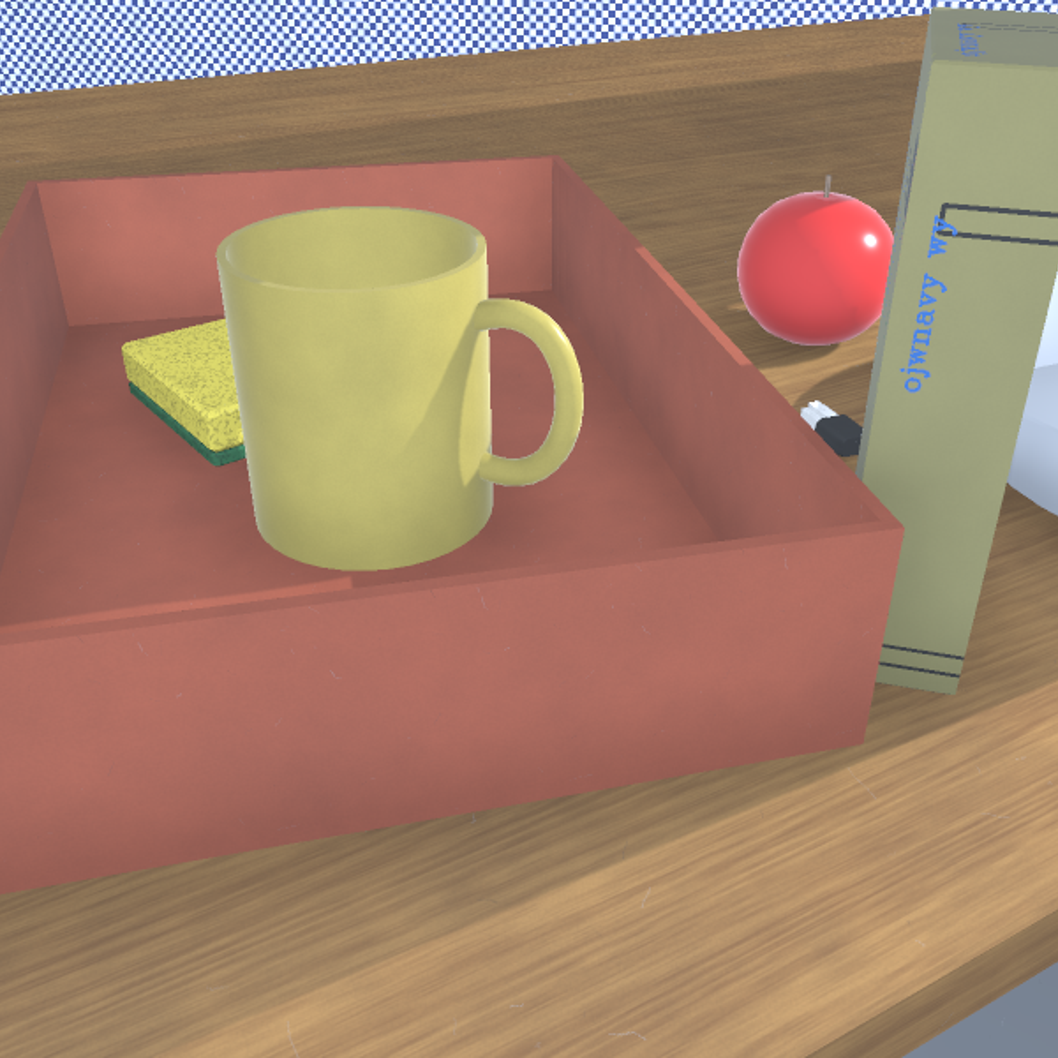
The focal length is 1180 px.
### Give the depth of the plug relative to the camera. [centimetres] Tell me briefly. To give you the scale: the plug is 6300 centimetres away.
6300 centimetres can't be right. It looks like about 49.5 centimetres.

